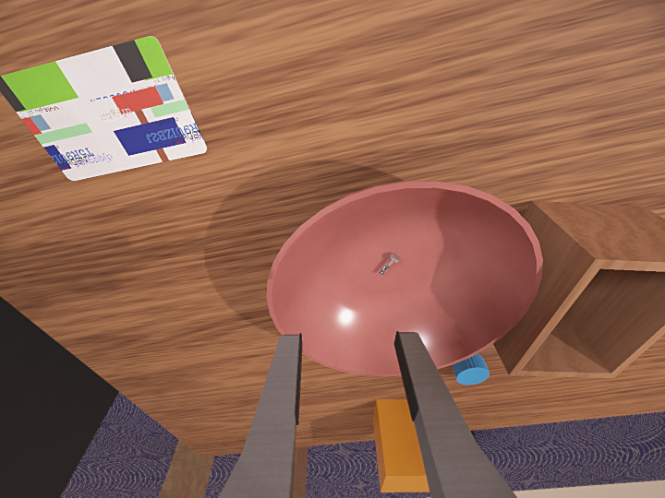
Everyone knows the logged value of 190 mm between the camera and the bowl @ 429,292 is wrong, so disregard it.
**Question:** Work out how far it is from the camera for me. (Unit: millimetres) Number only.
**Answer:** 227

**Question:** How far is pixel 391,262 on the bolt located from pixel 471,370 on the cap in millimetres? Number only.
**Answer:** 148

